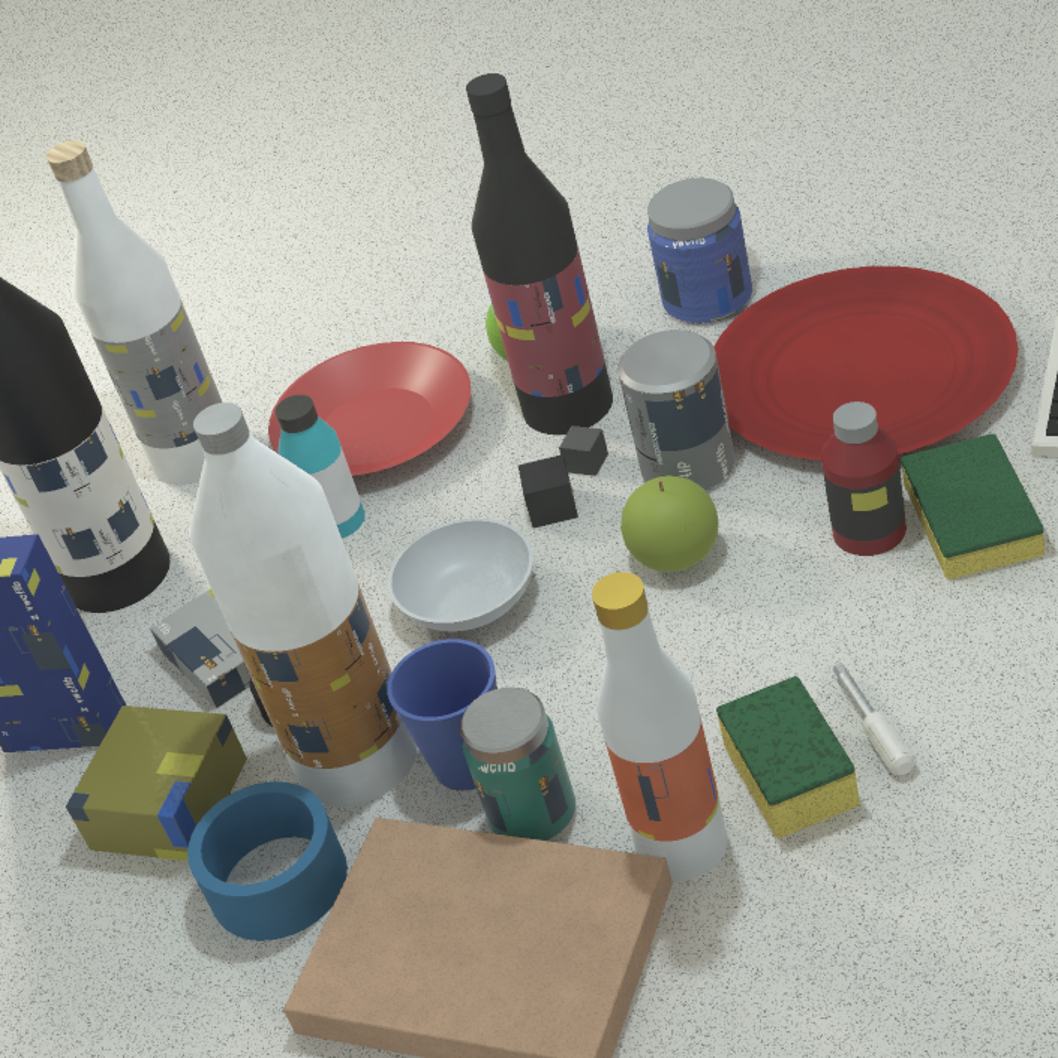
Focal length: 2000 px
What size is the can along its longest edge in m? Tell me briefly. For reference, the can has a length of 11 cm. Based on your figure, 0.11 meters.
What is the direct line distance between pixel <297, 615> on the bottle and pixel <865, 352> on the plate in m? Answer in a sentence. I get 0.57 meters.
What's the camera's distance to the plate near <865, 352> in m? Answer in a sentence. The camera is 1.58 meters from the plate near <865, 352>.
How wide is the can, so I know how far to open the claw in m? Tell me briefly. 0.07 meters
